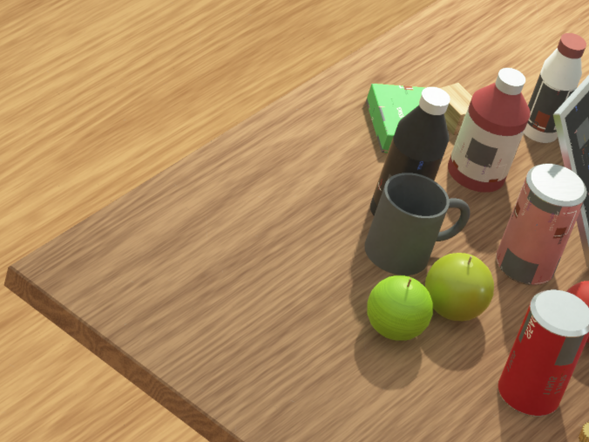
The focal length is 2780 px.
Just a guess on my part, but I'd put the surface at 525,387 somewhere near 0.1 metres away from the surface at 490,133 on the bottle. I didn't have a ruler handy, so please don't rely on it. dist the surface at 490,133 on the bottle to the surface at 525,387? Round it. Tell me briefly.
Around 0.3 metres, point to point.

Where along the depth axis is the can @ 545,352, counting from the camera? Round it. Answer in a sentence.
I'd estimate 2.8 metres.

